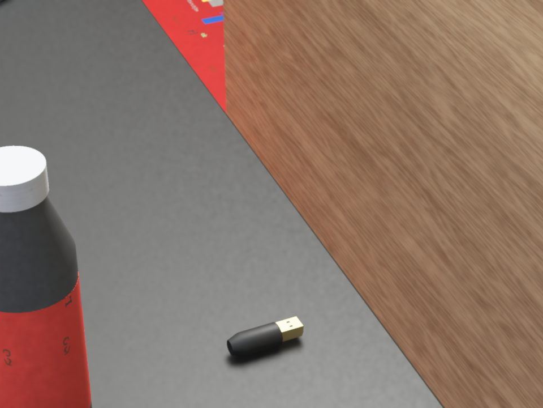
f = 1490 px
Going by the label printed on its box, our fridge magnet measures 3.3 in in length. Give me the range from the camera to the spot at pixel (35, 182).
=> Looks like 23.7 in.
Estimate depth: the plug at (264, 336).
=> Roughly 28.6 in from the viewpoint.
